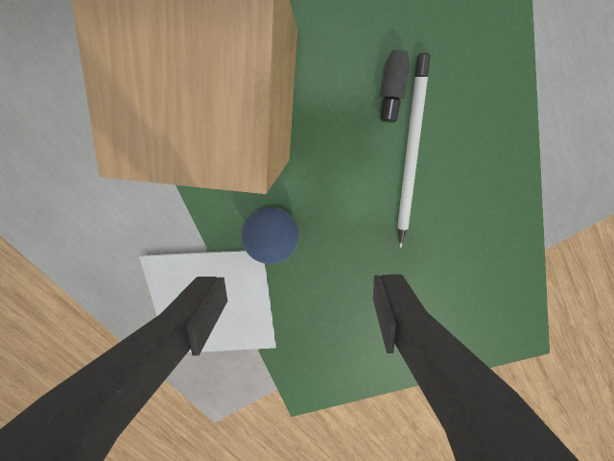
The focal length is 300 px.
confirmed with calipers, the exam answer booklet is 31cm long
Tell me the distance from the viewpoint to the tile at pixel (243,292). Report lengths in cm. ~23.5cm
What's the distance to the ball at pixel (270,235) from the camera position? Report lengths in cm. ~18.1cm
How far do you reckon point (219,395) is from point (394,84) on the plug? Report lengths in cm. ~28.9cm
